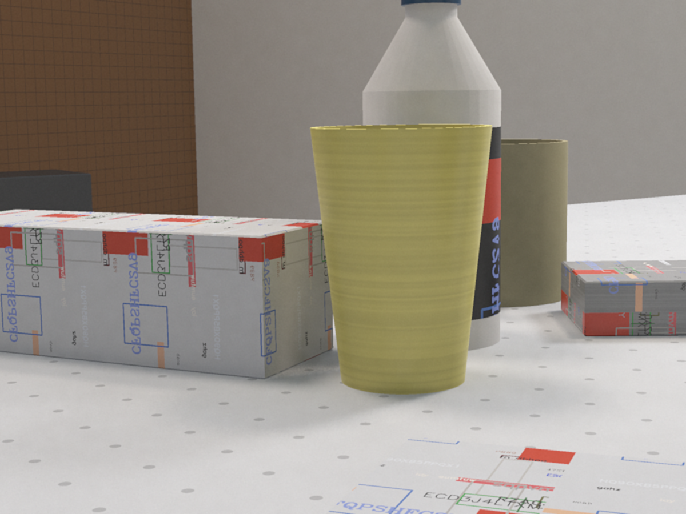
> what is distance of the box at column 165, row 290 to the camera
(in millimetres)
535
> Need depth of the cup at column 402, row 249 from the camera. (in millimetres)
474
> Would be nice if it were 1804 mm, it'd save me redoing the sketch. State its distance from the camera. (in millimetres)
474
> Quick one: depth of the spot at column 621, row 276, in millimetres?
613
